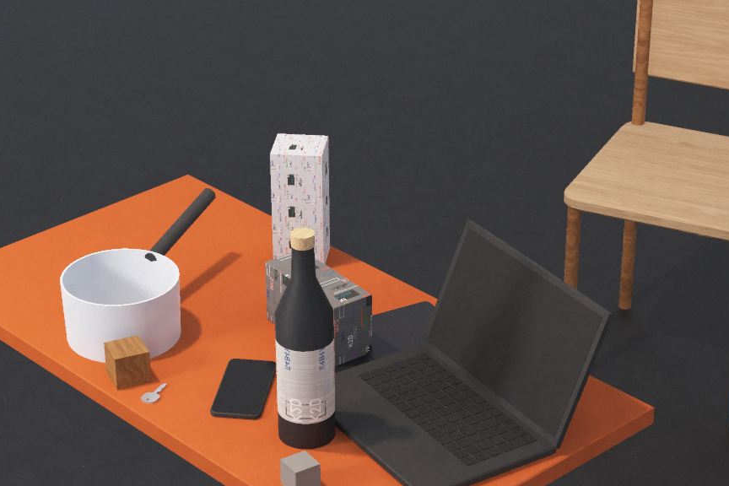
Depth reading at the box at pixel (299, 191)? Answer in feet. around 9.8 feet
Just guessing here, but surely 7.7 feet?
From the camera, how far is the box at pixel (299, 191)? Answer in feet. around 9.8 feet
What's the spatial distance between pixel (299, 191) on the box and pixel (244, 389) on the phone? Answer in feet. around 1.3 feet
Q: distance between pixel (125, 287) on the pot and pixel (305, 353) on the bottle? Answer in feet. around 1.6 feet
